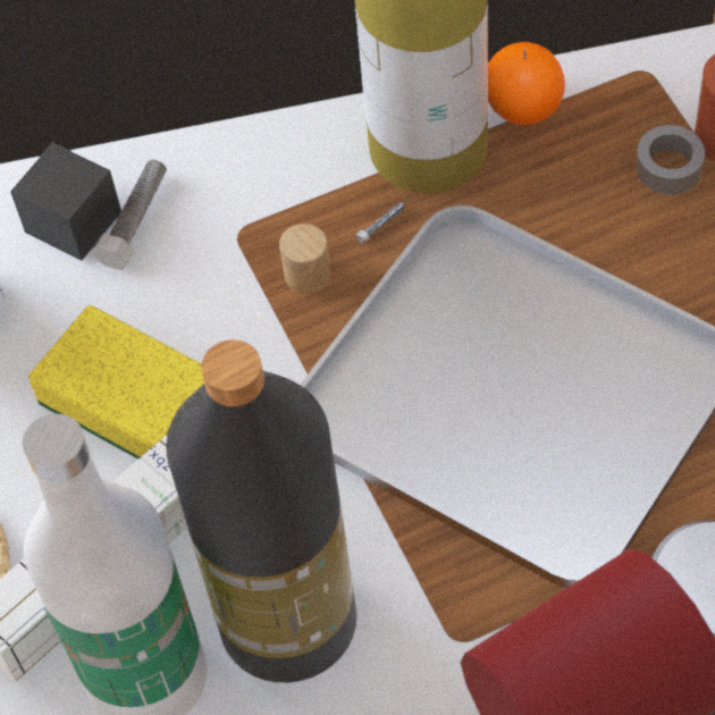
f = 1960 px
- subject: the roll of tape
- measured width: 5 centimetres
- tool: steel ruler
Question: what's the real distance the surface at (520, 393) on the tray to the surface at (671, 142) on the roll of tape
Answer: ~25 centimetres

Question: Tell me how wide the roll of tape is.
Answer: 5 centimetres

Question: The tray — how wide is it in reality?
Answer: ~26 centimetres

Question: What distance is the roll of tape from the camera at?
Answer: ~149 centimetres

